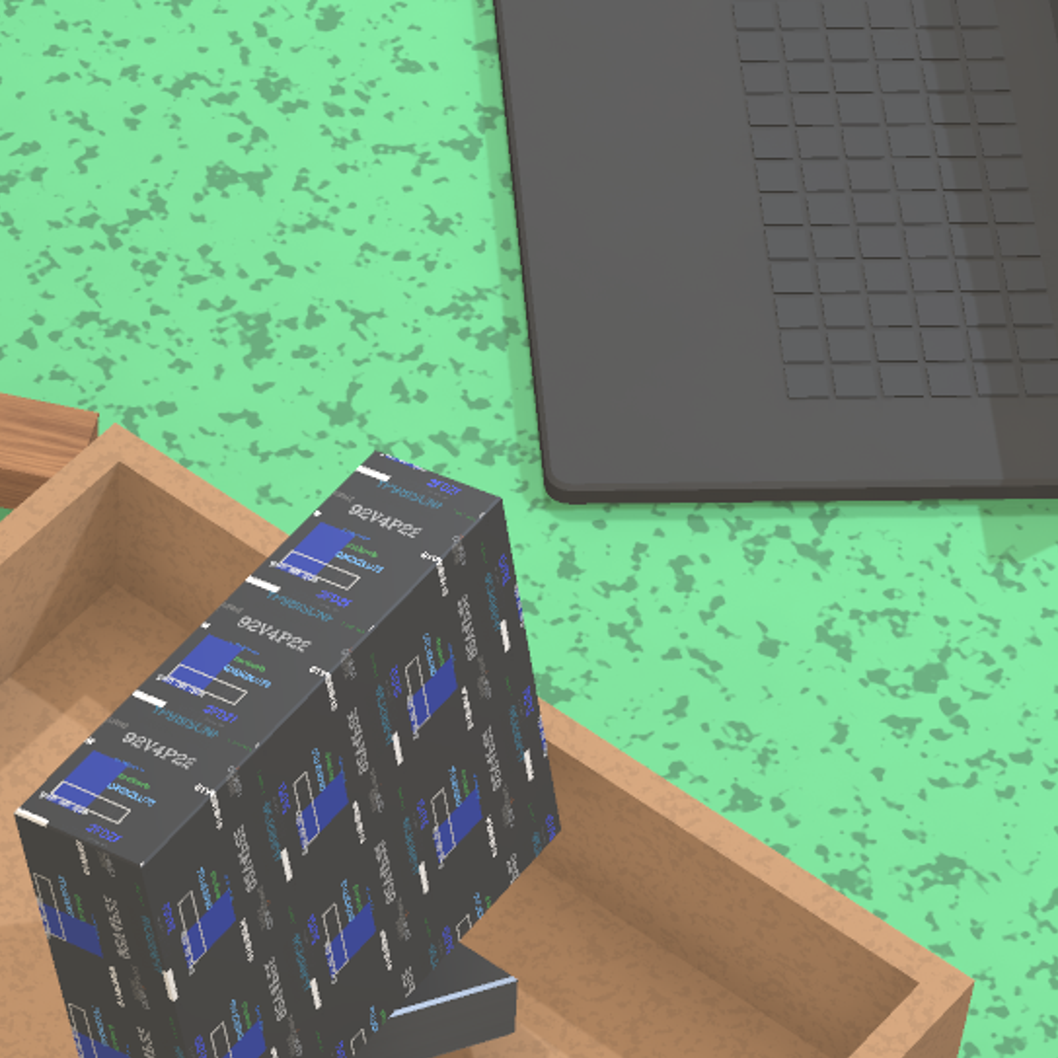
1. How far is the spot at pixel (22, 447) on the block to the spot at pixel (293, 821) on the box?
36 cm
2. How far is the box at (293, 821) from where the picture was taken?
195 cm
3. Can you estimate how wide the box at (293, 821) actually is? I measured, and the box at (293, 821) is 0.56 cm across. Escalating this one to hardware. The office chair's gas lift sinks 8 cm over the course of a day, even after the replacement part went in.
It looks closer to 23 cm, so I'd double-check that 0.56 cm.
